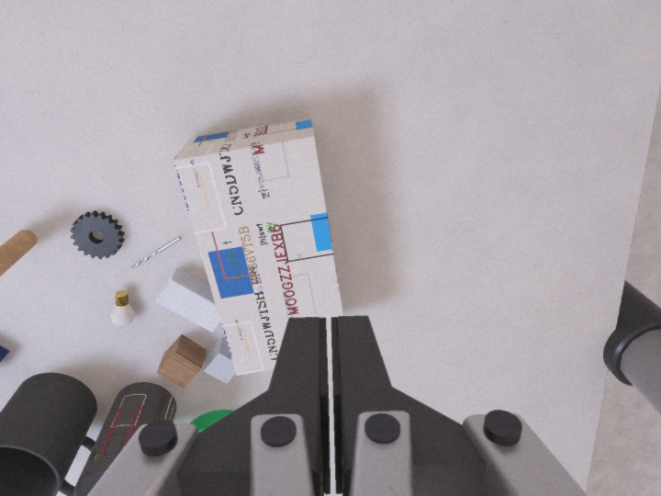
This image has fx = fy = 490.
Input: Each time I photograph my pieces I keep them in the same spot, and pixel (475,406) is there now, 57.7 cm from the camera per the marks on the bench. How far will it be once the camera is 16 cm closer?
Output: 41.7 cm
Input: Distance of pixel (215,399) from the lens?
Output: around 54.4 cm
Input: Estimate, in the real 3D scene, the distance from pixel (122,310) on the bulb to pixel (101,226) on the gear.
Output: around 8.3 cm
